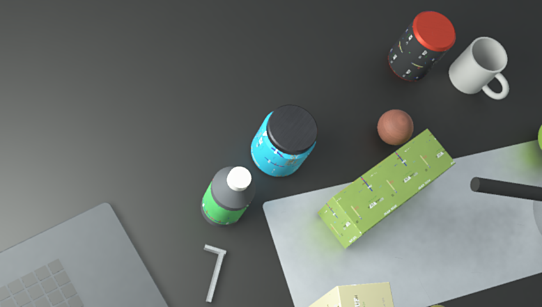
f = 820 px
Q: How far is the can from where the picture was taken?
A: 1.28 m
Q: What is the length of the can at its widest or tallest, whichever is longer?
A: 0.12 m
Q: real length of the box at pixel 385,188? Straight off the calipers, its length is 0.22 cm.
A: It looks closer to 0.22 m, so I'd double-check that 0.22 cm.
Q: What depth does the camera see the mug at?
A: 1.35 m
